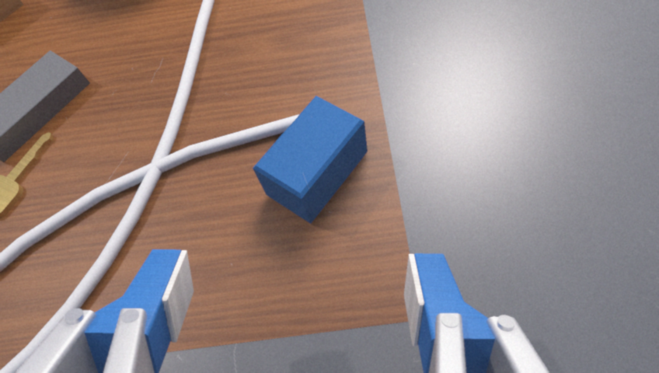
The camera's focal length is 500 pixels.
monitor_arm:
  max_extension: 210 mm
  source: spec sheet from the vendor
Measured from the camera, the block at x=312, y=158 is 218 mm away.
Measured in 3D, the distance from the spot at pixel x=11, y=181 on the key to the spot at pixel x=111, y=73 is 82 mm.
